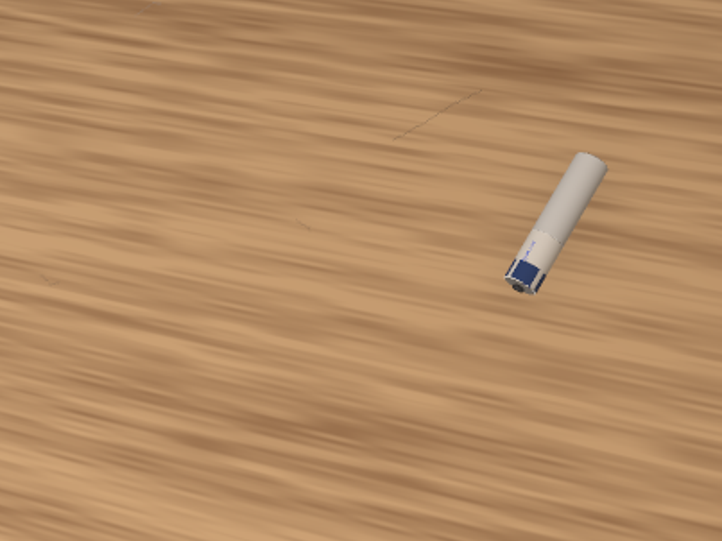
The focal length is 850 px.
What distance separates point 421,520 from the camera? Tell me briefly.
Point 421,520 sits about 24.4 cm away.
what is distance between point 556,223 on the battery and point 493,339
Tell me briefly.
Approximately 3.9 cm.
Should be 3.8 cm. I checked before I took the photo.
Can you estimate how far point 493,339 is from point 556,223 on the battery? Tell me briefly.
I get 3.8 cm.
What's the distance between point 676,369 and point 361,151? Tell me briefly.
It comes to 11.4 cm.
